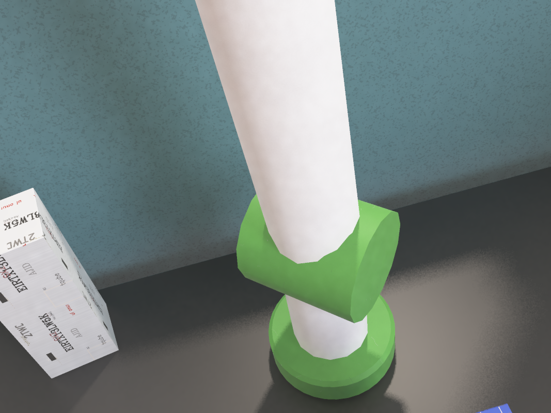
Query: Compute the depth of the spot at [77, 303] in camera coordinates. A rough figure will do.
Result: 61 cm
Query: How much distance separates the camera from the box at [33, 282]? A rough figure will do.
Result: 57 cm
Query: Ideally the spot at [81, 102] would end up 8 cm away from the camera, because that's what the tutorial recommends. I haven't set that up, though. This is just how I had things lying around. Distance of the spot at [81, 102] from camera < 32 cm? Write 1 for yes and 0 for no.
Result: 0
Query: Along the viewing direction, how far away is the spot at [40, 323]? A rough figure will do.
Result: 61 cm
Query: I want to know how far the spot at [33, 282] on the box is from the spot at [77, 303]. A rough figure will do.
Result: 5 cm
